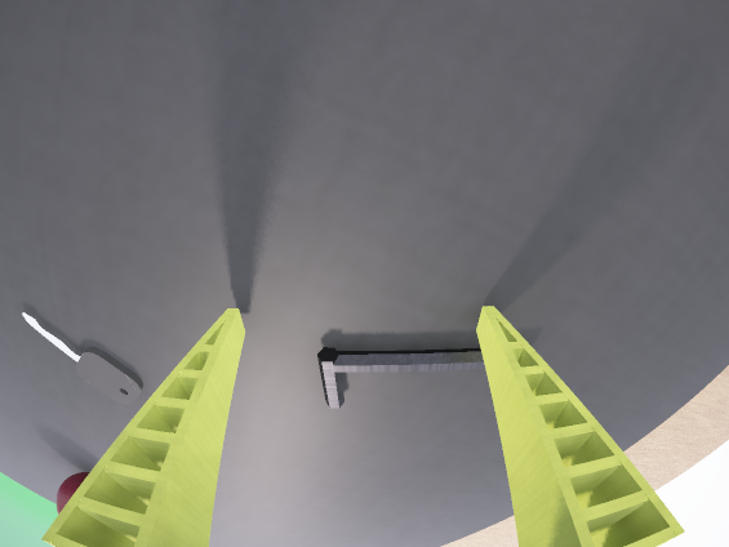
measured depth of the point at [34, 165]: 7 cm
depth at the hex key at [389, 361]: 10.2 cm
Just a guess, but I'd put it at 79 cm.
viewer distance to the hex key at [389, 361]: 10.2 cm
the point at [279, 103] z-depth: 6.6 cm
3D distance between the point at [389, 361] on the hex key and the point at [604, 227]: 6.8 cm
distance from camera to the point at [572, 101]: 6.3 cm
